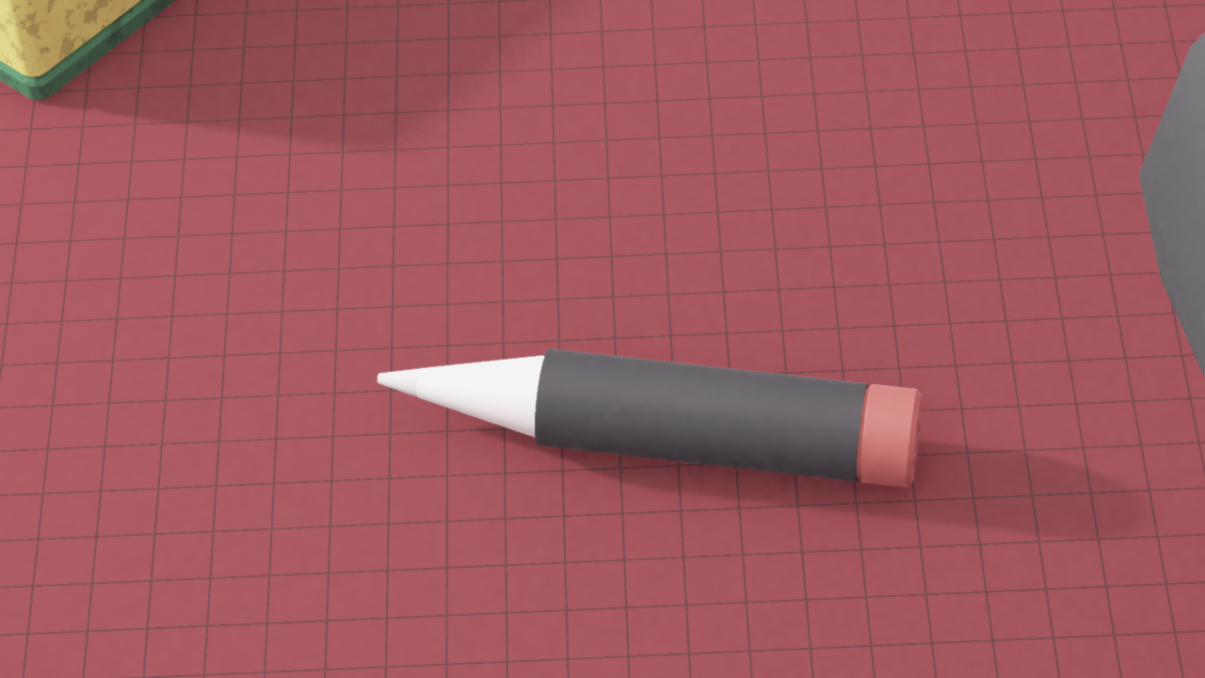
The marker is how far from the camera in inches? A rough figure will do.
The marker is at a depth of 24 inches.
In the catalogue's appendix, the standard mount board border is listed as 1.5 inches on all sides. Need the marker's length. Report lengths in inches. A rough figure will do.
The true length of the marker, not its pixel size, is 4 inches.
